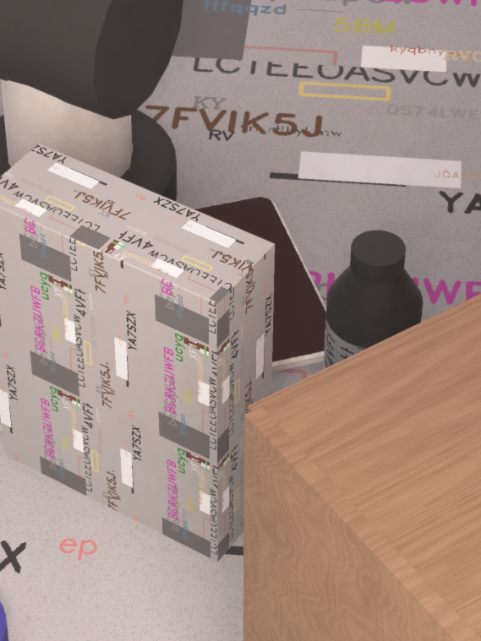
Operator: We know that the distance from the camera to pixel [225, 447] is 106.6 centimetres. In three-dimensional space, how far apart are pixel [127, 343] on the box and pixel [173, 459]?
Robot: 7.7 centimetres
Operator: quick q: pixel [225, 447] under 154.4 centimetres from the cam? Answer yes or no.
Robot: yes
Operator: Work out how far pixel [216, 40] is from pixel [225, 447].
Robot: 48.7 centimetres
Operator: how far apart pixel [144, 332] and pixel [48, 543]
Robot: 16.3 centimetres
